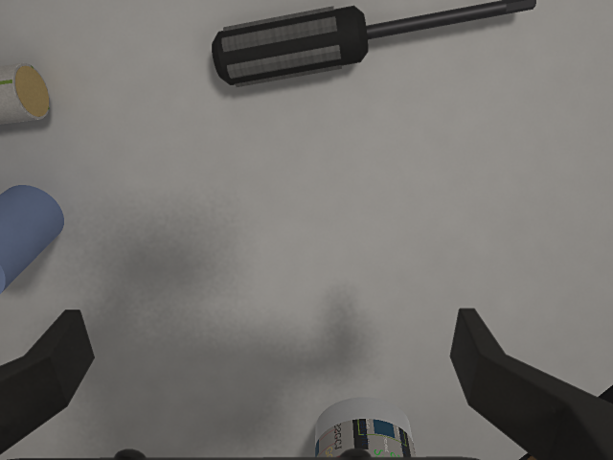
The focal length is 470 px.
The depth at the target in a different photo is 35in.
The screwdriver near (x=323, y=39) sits 6.2in from the camera.
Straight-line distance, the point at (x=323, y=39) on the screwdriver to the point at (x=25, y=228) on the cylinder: 5.6in.
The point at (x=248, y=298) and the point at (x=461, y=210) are 4.4in apart.
